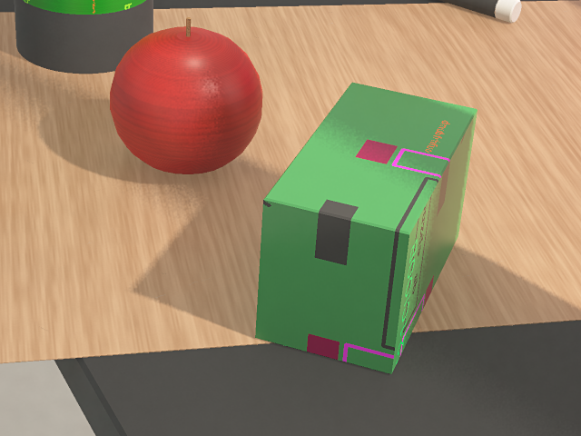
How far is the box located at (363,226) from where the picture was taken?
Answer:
around 57.5 cm
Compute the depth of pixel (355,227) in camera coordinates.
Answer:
around 57.7 cm
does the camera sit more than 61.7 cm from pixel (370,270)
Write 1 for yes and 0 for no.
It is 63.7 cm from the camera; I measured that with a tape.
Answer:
1
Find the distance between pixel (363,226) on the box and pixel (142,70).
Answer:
around 20.7 cm
